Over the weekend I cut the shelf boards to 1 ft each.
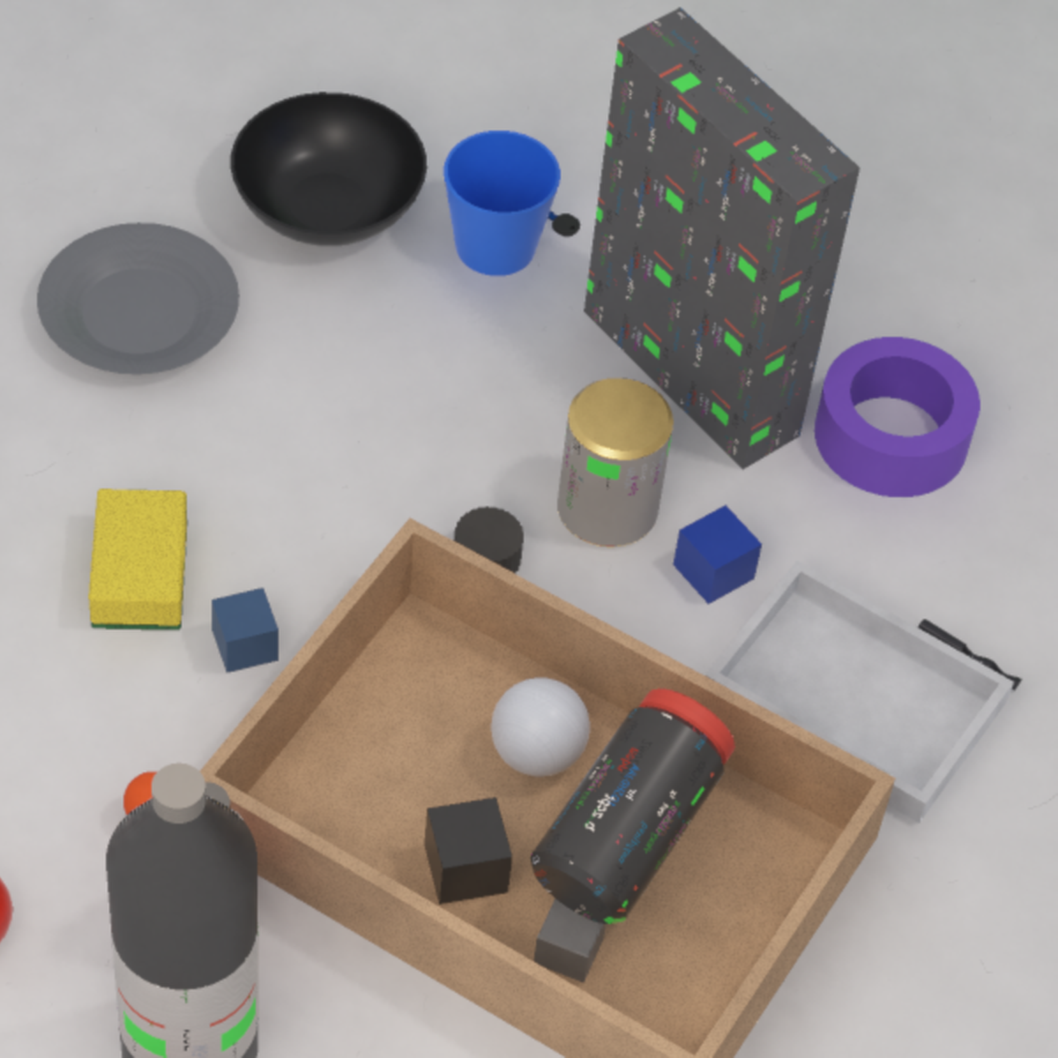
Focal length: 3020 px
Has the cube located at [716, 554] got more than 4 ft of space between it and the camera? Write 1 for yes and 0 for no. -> 1
